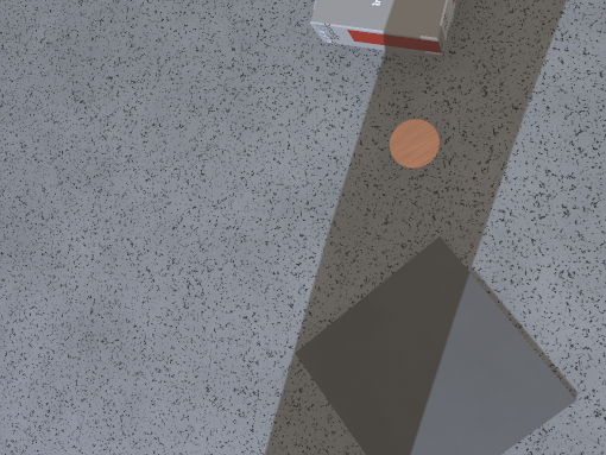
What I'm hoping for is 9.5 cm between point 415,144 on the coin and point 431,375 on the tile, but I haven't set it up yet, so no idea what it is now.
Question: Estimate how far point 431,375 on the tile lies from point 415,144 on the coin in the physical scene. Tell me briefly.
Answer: Approximately 11.6 cm.

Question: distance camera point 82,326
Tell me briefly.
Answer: Approximately 37.2 cm.

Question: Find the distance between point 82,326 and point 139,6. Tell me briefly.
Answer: Approximately 19.8 cm.

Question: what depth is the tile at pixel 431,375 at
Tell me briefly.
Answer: Maybe 30.4 cm.

